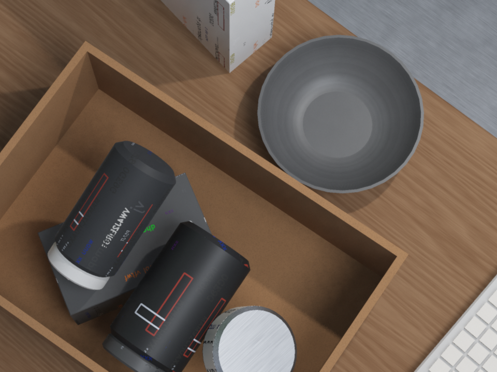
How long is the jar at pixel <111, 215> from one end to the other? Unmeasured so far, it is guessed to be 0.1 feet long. 0.5 feet
